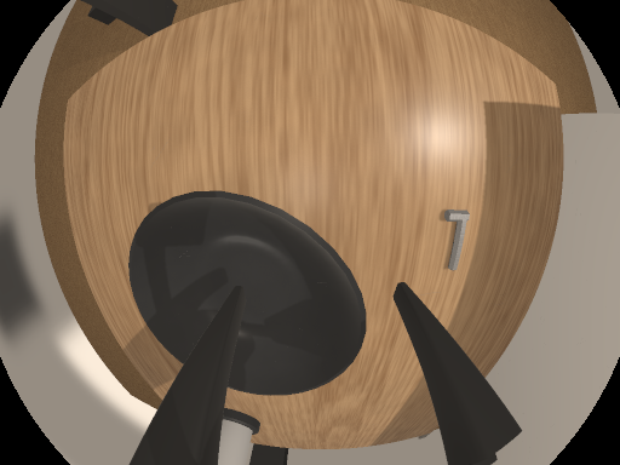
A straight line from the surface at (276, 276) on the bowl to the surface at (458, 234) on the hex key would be 14.1 cm long.
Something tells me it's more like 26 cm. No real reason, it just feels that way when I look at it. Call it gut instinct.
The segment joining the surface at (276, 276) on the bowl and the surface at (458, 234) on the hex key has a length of 14.1 cm.
